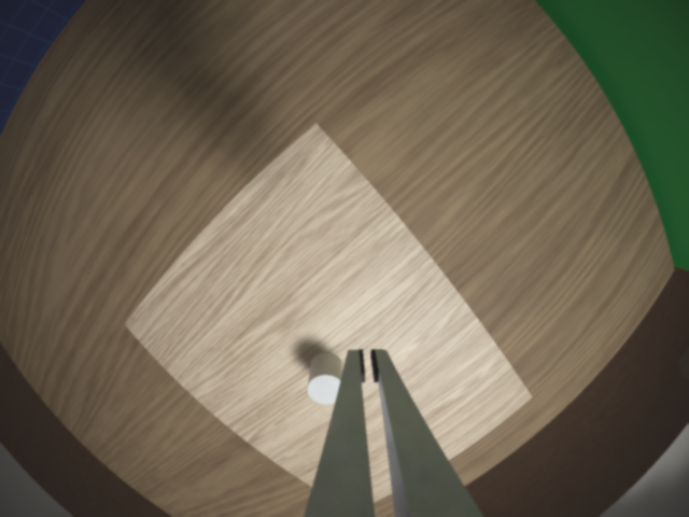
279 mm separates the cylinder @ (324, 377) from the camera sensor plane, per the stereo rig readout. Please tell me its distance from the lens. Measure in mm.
279mm
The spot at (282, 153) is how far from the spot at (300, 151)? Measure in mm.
approximately 18mm
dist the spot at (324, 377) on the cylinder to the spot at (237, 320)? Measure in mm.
approximately 111mm
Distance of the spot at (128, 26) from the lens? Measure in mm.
approximately 242mm
